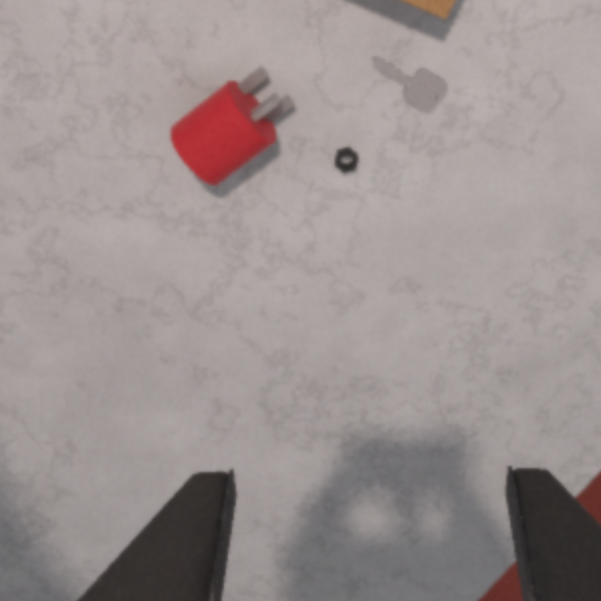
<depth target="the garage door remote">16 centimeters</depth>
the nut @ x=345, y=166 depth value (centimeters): 56
